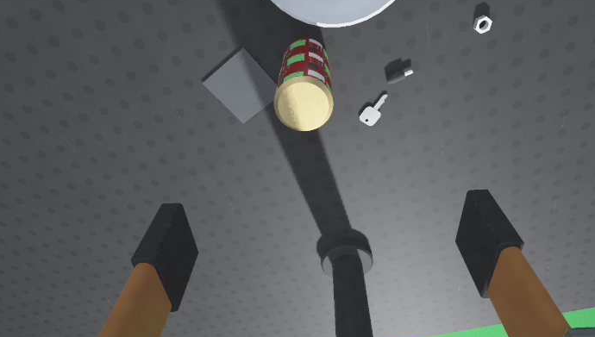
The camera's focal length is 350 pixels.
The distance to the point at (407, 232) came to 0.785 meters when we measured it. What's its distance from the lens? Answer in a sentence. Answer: The depth is 0.785 meters.
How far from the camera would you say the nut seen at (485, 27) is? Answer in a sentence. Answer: The depth is 0.525 meters.
